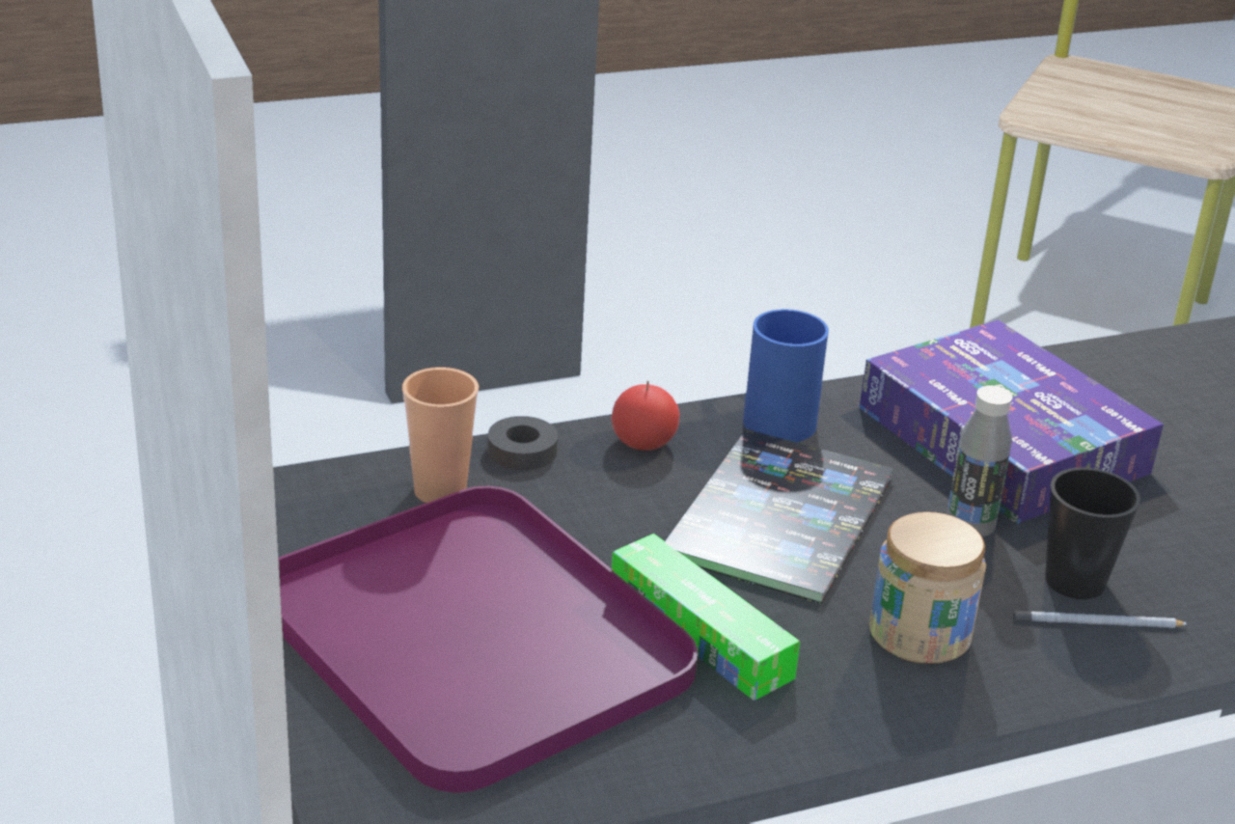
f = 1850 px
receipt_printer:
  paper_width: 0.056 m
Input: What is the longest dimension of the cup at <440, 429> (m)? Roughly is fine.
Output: 0.1
